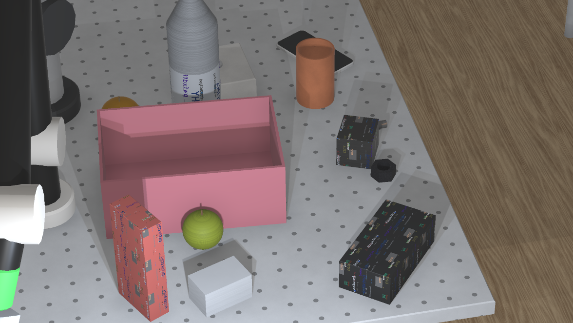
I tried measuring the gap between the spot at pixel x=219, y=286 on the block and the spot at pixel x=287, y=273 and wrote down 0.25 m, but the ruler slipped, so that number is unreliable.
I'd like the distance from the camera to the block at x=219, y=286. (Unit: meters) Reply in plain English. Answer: Around 2.52 m.
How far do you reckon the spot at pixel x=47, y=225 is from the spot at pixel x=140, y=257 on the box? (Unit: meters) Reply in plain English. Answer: It comes to 0.3 m.
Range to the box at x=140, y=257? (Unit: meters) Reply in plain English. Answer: The depth is 2.46 m.
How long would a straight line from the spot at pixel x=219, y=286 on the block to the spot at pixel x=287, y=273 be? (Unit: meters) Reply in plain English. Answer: Estimated: 0.14 m.
